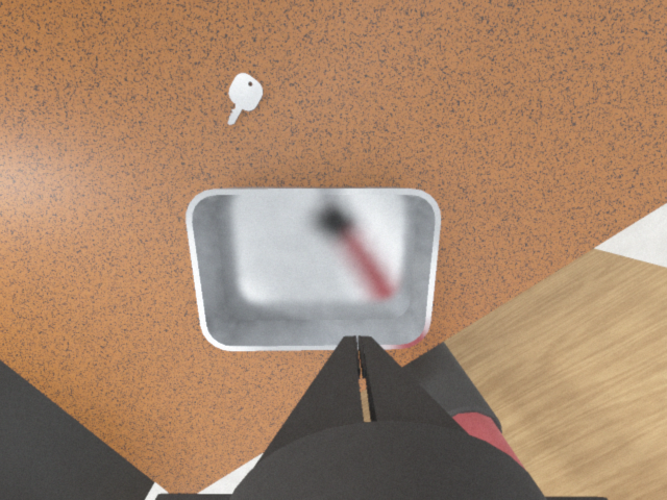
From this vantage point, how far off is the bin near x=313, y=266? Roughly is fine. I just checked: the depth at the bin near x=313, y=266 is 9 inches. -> 9 inches
